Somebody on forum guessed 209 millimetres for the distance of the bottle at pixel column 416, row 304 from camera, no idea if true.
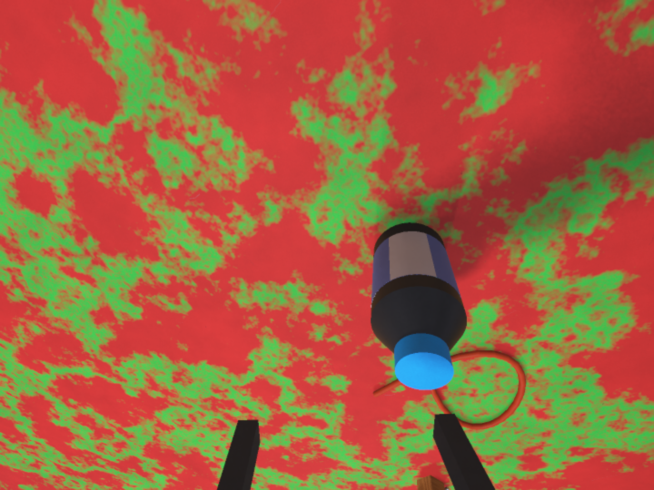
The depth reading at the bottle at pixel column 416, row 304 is 182 millimetres.
